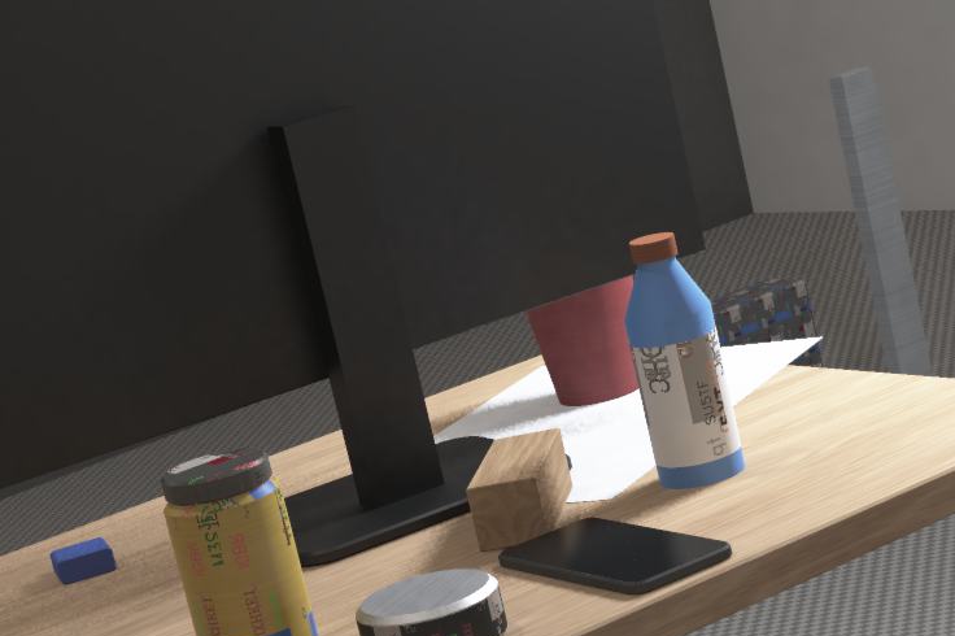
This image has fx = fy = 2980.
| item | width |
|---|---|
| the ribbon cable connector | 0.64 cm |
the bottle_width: 6 cm
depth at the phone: 182 cm
